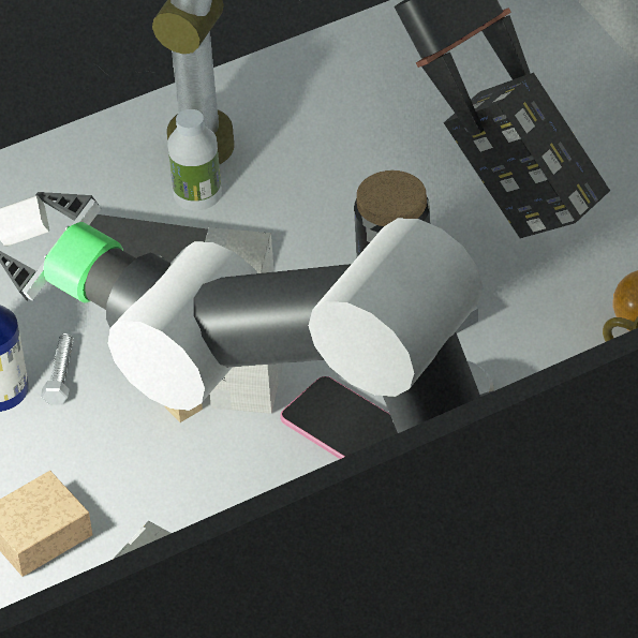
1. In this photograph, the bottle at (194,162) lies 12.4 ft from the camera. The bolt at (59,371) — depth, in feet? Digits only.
11.9
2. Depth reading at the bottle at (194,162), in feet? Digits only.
12.4
